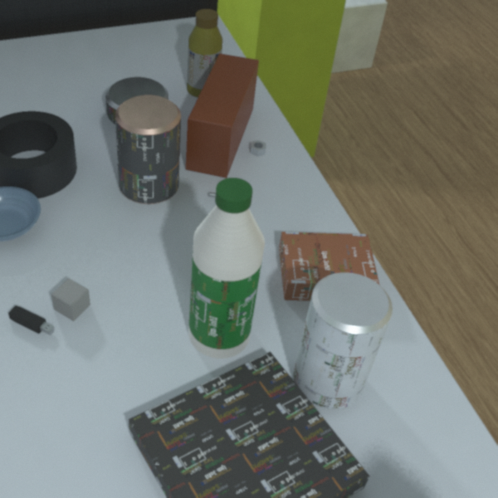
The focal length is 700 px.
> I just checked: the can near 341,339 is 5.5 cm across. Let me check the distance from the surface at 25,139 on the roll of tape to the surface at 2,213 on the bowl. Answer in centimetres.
10.9
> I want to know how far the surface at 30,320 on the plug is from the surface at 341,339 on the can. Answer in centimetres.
27.1
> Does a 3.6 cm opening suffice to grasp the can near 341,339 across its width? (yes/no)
No.
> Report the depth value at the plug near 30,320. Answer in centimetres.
61.4
